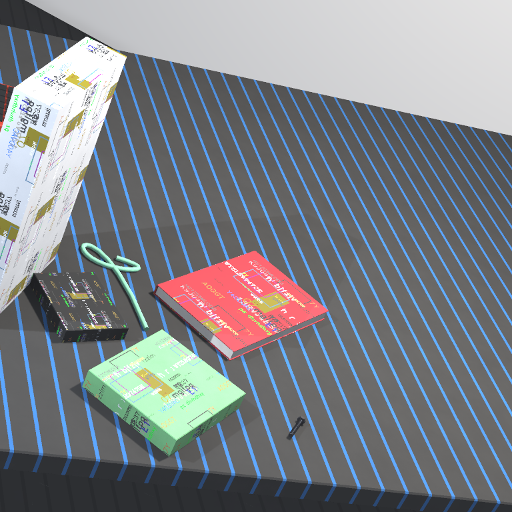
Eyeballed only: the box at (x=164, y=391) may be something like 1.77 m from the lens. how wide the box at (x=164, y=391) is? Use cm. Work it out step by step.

Distance: about 160.4 cm
Edges: (118, 353), (211, 427)
Apparent size = sqrt((211 - 118)^2 + (427 - 353)^2) = 119 px
Focal length: about 1350 px
Actual size = distance * apparent size / focal length = 160.4 * 119 / 1350 = 14.1 cm
